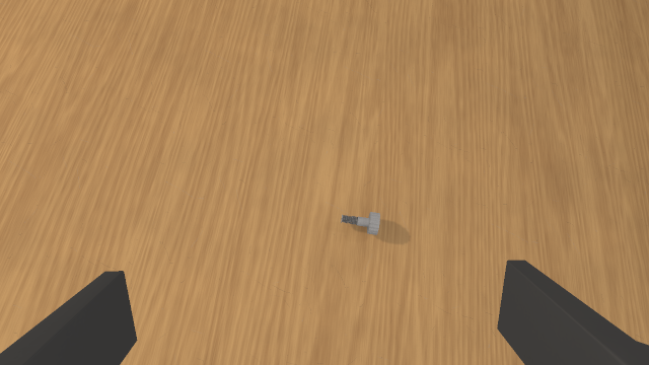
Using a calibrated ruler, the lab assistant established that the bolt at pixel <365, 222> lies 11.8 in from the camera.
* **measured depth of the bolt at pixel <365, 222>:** 11.8 in
